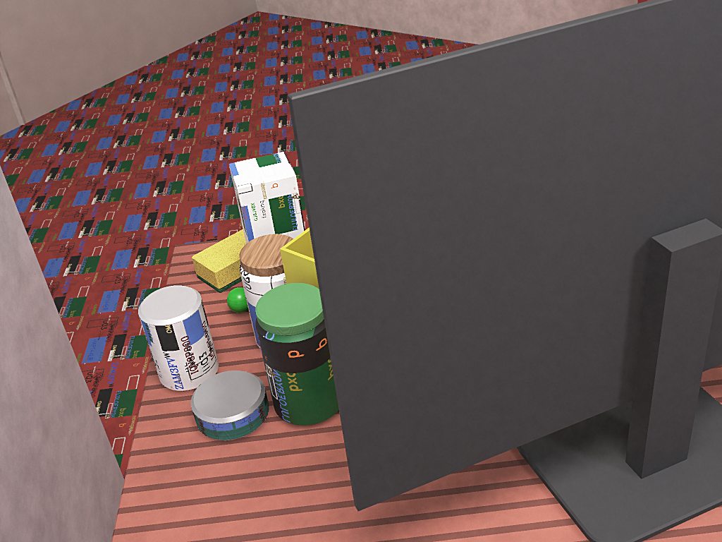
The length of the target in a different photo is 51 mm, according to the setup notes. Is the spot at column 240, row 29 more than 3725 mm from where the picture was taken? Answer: yes
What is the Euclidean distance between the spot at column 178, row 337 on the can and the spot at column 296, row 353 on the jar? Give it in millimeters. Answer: 165 mm
